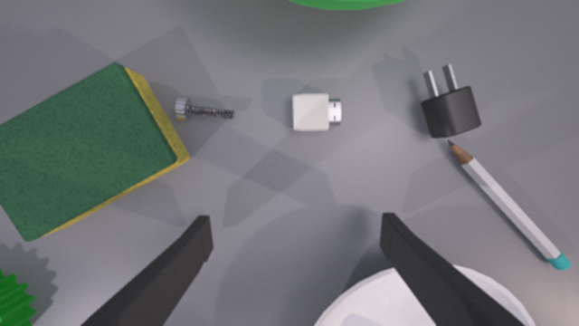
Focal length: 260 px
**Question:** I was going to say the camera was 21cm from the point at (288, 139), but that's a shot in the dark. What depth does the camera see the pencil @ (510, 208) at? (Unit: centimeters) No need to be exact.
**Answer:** 17cm

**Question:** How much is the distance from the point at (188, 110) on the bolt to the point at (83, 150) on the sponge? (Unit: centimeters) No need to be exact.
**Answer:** 6cm

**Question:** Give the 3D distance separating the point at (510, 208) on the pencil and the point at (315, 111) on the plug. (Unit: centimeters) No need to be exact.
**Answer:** 14cm

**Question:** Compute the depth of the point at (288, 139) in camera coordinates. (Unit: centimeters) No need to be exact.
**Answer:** 17cm

